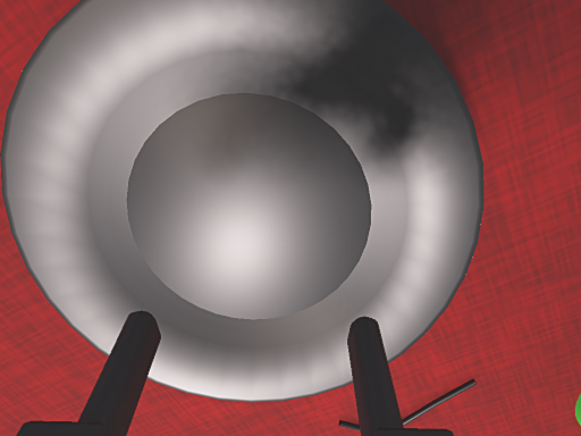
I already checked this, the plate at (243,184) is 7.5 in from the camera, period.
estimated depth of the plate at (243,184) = 7.5 in.
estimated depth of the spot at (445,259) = 7.5 in.
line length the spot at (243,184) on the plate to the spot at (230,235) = 1.3 in.
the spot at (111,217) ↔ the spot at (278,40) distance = 5.3 in.
